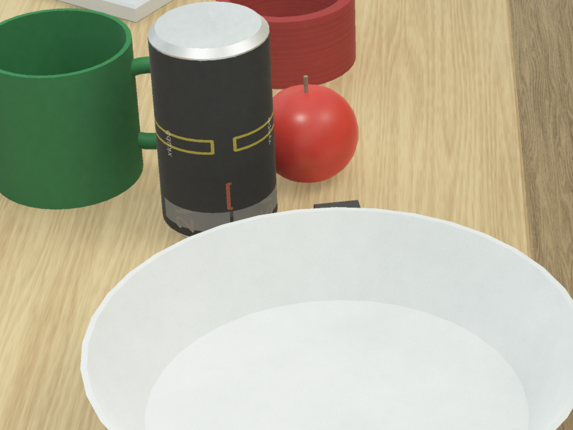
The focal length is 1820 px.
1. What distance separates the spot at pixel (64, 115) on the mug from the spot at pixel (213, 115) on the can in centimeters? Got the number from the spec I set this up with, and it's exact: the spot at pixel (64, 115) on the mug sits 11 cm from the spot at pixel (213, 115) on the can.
11
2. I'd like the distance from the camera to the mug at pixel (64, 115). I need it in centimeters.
111.2
